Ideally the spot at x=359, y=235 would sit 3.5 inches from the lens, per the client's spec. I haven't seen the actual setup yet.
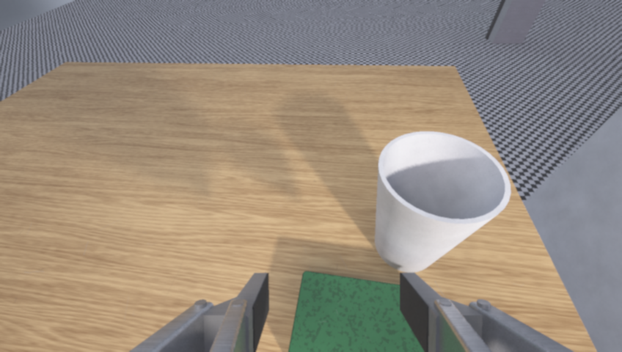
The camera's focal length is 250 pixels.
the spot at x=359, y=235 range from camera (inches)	10
